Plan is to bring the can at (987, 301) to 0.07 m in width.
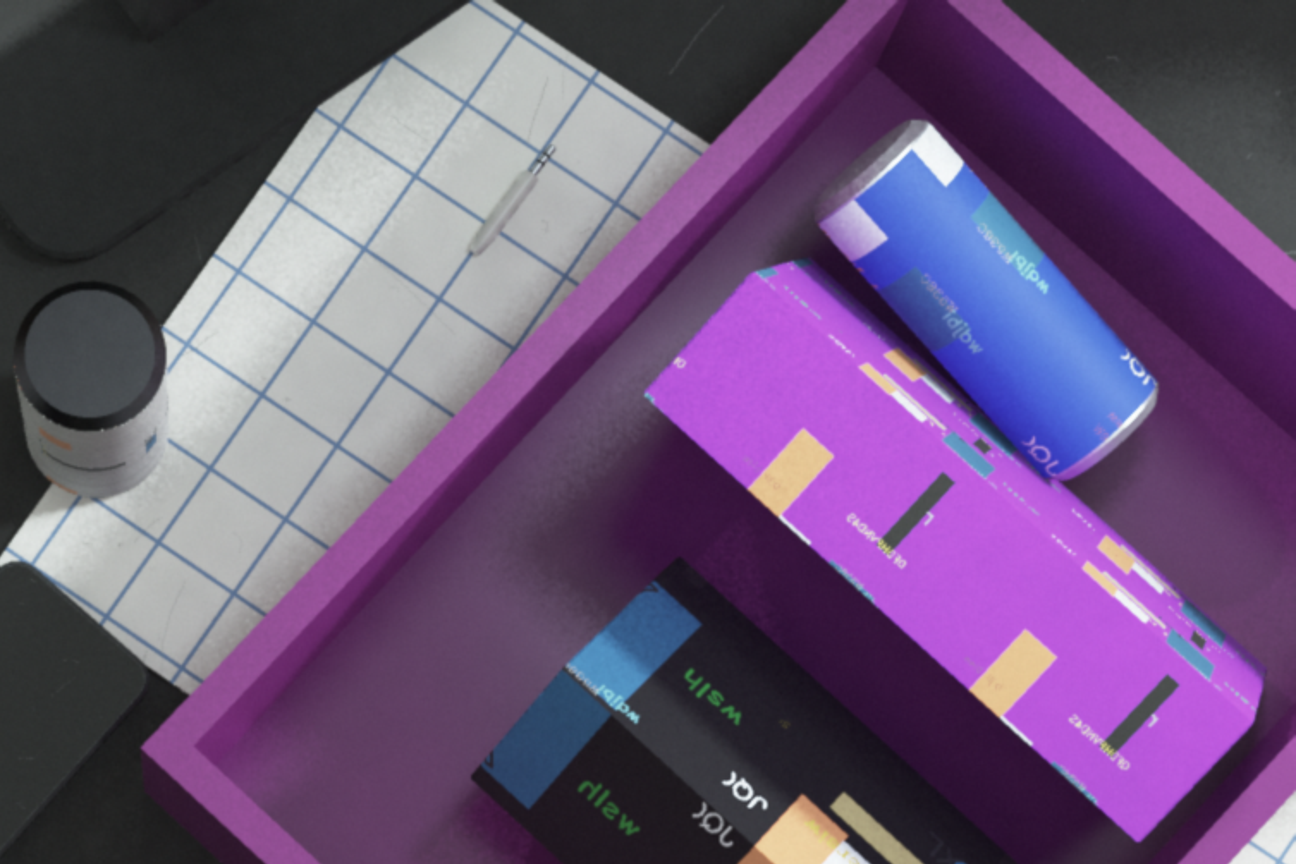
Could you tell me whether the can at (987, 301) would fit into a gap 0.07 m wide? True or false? true
